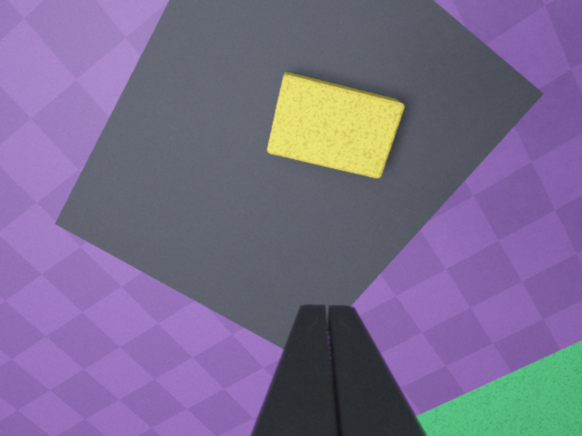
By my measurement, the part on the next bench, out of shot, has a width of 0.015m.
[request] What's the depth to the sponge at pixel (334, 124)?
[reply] 0.323m.
